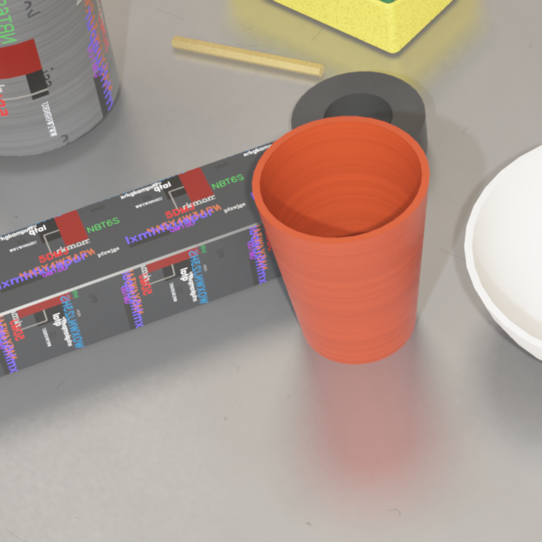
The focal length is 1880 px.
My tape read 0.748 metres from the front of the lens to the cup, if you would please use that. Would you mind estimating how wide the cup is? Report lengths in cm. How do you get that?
Distance = 74.8 cm (your figure)
Edge pixels: (266, 232), (422, 246)
Size in pixels = sqrt((422 - 266)^2 + (246 - 232)^2) = 157 px
Actual size = distance * size in pixels / focal length = 74.8 * 157 / 1880 = 6.2 cm
